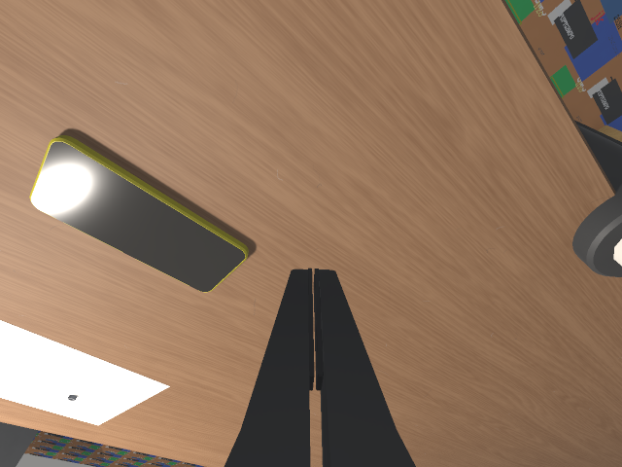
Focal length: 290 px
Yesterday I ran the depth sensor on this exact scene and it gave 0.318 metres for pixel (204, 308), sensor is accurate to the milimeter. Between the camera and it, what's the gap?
0.318 metres
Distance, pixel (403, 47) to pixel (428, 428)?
Approximately 0.606 metres
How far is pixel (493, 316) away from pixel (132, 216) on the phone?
Approximately 0.367 metres
